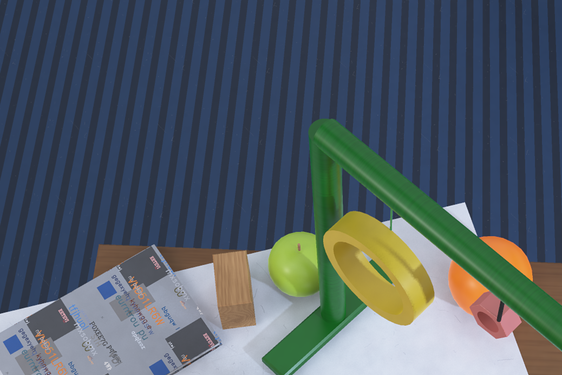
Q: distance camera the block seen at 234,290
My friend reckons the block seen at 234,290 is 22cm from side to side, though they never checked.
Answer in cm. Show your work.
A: Physical size ≈ 3.3 cm
Edges: (216, 292), (251, 287)
Size in the image = sqrt((251 - 216)^2 + (292 - 287)^2) = 35 px
Focal length ≈ 1270 px
Distance from the camera = focal length * physical size / size in the image = 1270 * 3.3 / 35 = 119.7 cm
